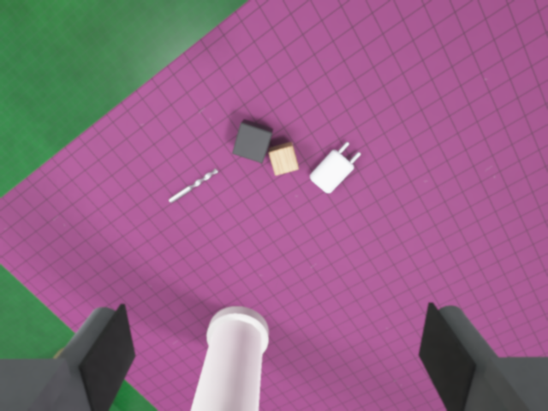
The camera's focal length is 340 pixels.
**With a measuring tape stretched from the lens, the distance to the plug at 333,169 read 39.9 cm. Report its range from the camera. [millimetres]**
399 mm

